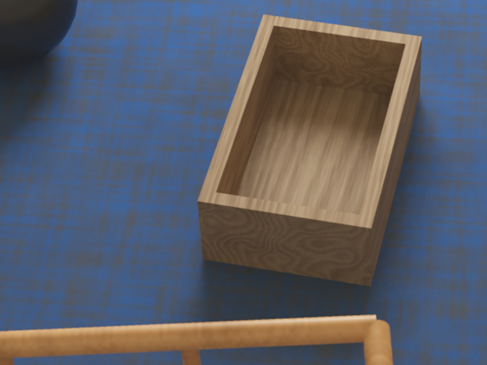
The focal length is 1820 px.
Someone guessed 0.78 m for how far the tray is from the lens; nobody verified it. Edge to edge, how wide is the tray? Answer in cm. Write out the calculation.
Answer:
Distance ≈ 74.6 cm
Edge pixels: (224, 125), (400, 170)
Span in pixels = sqrt((400 - 224)^2 + (170 - 125)^2) = 182 px
Actual span = distance * span in pixels / focal length = 74.6 * 182 / 1820 = 7.5 cm
